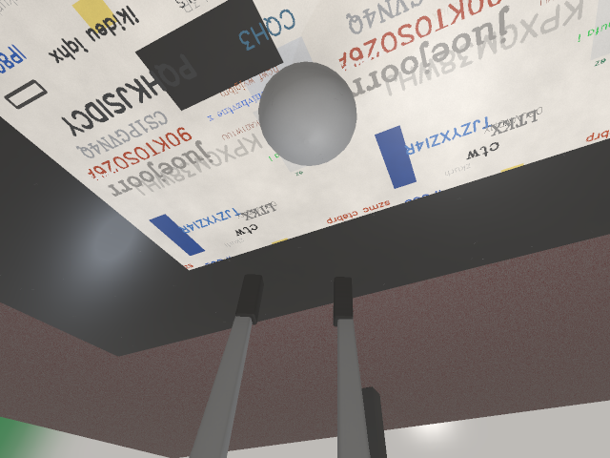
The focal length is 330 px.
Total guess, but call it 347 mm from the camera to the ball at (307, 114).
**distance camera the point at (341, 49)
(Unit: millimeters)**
226 mm

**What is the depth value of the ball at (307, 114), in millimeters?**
195 mm

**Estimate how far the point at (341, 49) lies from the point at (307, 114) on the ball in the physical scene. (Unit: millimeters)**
68 mm

